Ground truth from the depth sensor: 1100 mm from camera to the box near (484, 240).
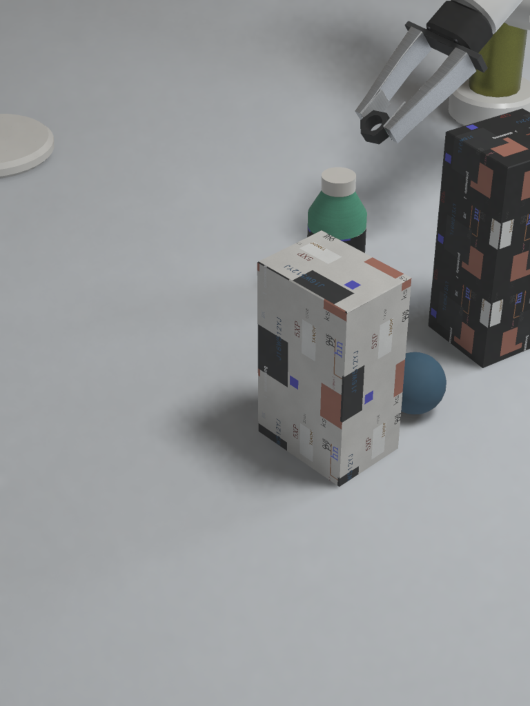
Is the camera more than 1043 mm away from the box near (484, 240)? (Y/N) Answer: Y
